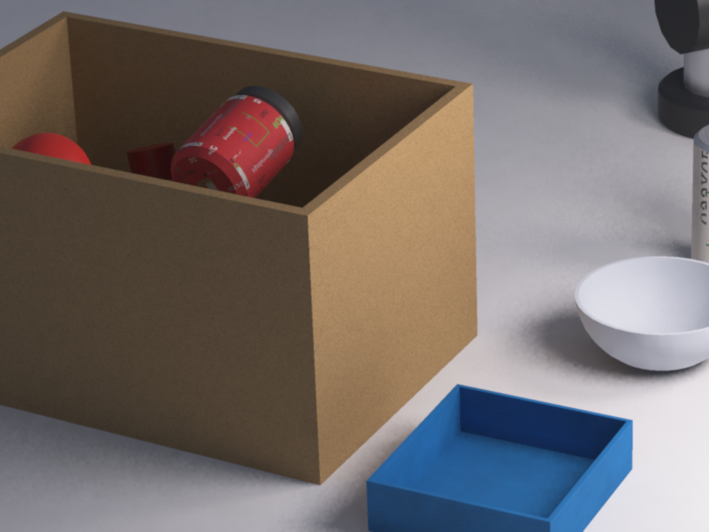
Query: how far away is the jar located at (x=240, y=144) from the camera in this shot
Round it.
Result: Approx. 2.2 m
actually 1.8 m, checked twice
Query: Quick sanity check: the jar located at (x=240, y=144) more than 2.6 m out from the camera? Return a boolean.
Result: False
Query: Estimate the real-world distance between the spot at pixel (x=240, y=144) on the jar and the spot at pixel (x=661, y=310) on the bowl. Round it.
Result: Approx. 0.3 m
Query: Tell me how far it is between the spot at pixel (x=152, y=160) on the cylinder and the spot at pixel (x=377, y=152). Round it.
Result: Approx. 0.2 m
